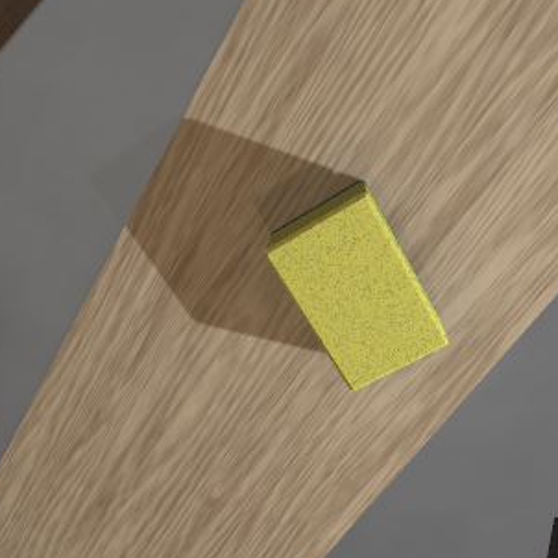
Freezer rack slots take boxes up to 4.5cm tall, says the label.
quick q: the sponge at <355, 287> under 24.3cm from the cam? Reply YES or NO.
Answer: NO.
